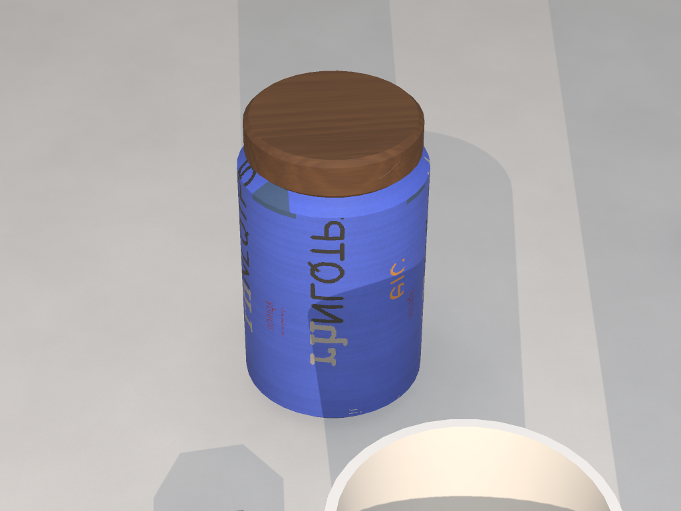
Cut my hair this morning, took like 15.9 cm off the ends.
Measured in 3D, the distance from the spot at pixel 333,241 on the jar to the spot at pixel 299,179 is 2.5 cm.
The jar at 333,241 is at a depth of 47.7 cm.
